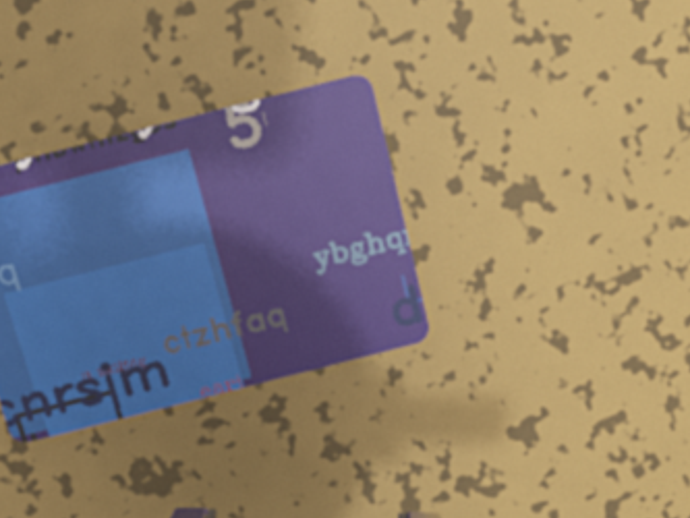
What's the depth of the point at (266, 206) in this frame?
roughly 215 millimeters

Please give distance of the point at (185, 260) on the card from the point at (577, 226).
roughly 77 millimeters

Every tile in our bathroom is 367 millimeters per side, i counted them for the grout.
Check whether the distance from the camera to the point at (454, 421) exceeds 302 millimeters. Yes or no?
no

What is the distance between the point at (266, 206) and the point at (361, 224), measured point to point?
roughly 19 millimeters

